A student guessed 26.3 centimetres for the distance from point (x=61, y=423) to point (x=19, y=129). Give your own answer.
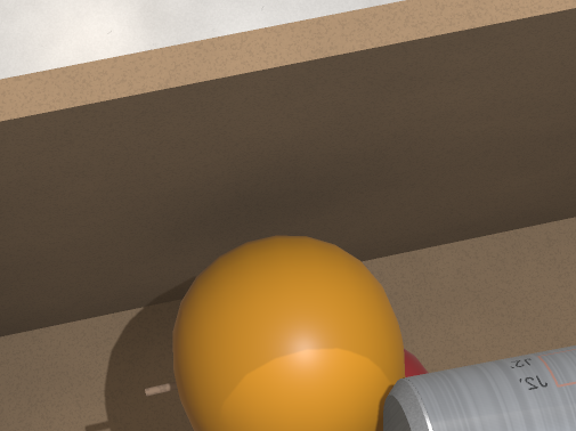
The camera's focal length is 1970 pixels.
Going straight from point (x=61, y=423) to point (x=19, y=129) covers 21.2 centimetres.
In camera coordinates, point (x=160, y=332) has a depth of 71.5 centimetres.
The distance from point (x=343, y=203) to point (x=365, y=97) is 10 centimetres.
